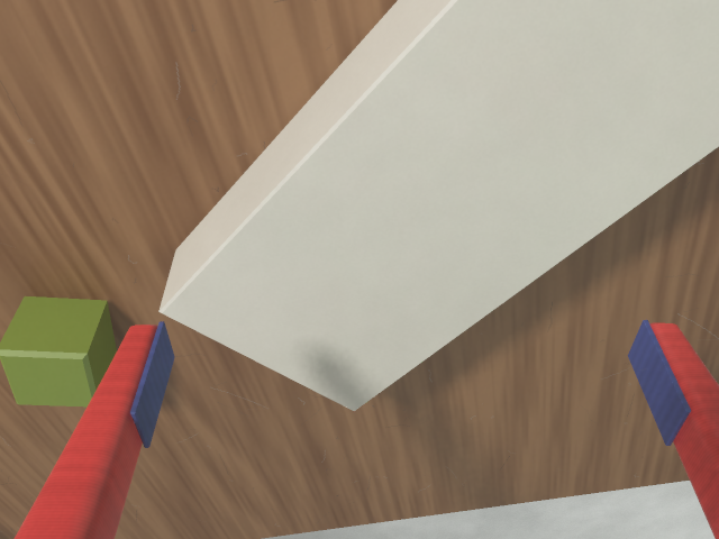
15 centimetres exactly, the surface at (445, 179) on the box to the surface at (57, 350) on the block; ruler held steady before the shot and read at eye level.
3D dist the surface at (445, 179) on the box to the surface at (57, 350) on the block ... 15 centimetres
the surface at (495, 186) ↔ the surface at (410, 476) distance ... 21 centimetres
